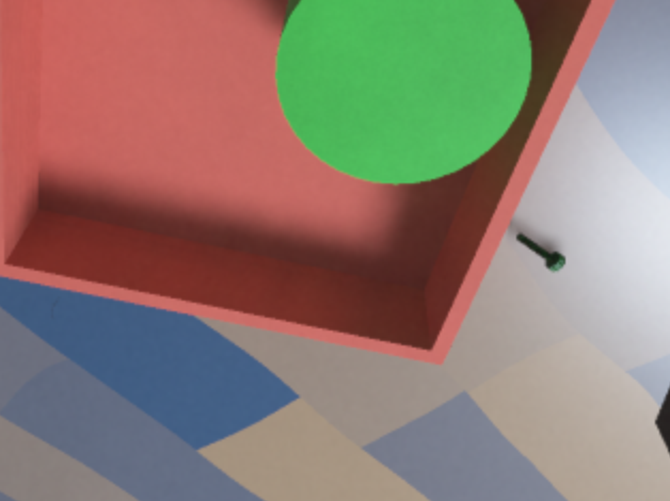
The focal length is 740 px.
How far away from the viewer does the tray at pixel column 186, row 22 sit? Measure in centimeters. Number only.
22.5

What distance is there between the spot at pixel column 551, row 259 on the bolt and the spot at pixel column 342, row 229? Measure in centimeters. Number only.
7.7

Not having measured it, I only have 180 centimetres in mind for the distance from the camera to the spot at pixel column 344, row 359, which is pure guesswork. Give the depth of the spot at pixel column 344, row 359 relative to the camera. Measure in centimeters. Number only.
31.6

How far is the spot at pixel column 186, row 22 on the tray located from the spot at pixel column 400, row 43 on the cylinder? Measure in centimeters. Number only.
8.3

